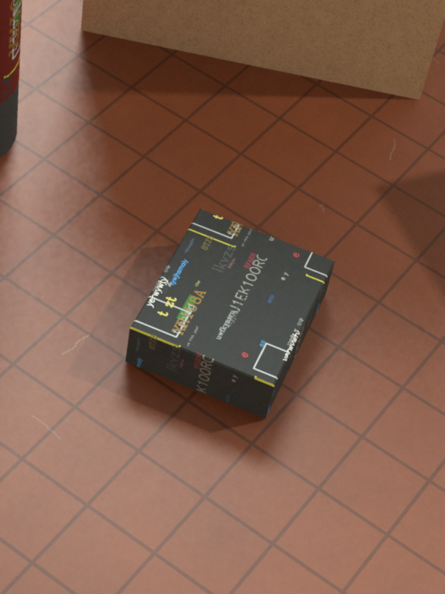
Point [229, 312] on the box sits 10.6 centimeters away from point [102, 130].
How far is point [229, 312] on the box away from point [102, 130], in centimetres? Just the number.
10.6

